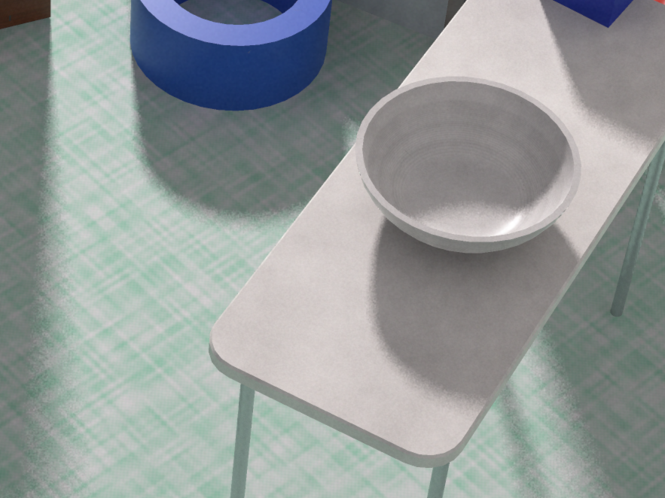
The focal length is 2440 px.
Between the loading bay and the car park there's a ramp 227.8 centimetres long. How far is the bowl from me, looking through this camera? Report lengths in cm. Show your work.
Real size ≈ 9.3 cm
Edges: (357, 164), (581, 164)
Size in the image = 581 − 357 = 224 px
Depth = focal length × real size ÷ size in the image = 2440 × 9.3 ÷ 224 = 101.3 cm
